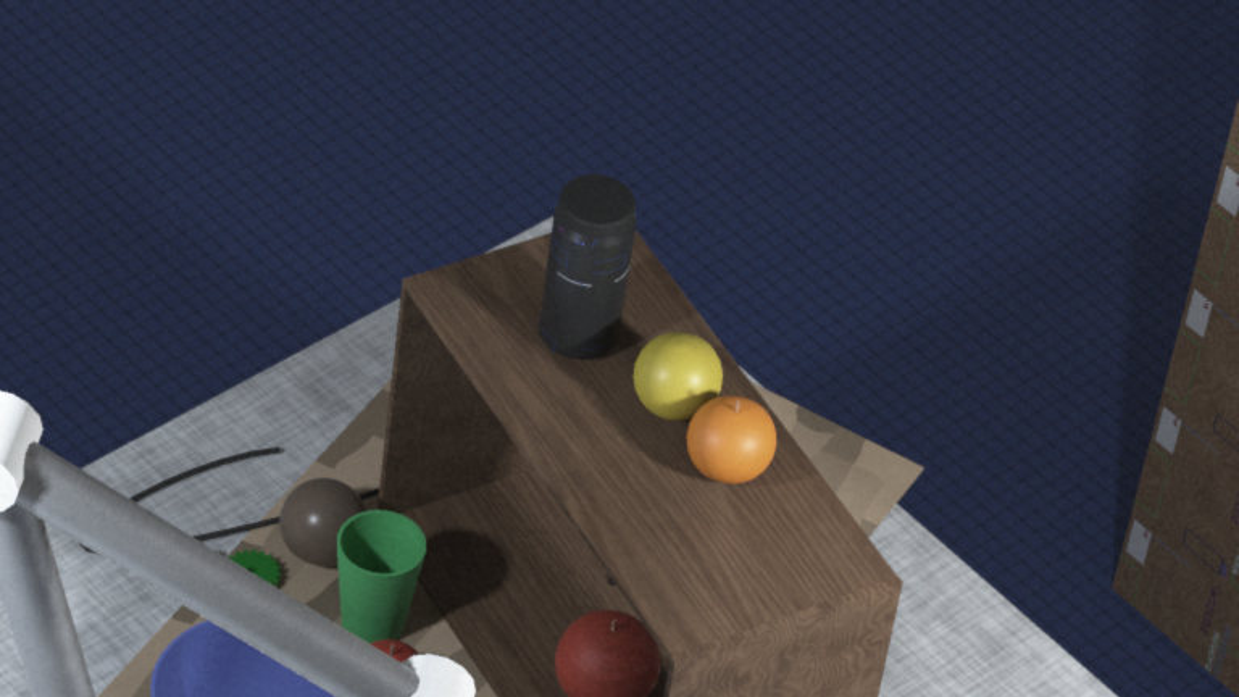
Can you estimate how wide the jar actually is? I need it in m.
0.06 m
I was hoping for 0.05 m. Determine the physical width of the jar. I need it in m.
0.06 m
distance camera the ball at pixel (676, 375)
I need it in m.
4.07 m
